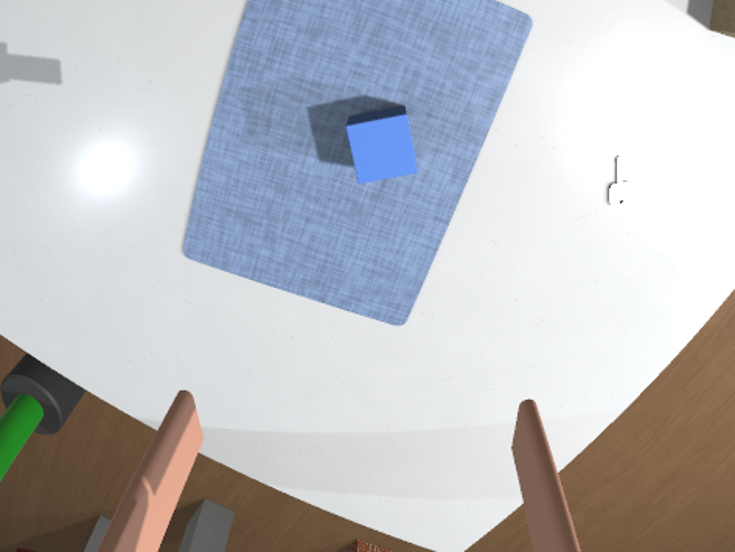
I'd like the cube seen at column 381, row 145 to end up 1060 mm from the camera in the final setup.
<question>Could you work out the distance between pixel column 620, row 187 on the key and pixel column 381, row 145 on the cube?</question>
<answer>213 mm</answer>
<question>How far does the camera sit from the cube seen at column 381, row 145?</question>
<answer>374 mm</answer>
